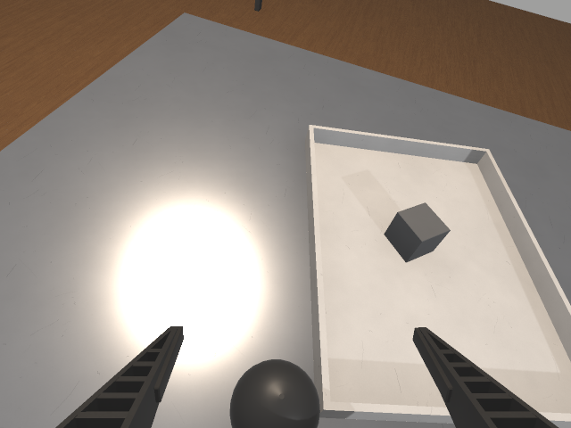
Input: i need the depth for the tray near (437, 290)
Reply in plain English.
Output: 33.8 cm, roughly.
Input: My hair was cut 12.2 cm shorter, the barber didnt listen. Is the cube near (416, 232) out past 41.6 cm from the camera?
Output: no
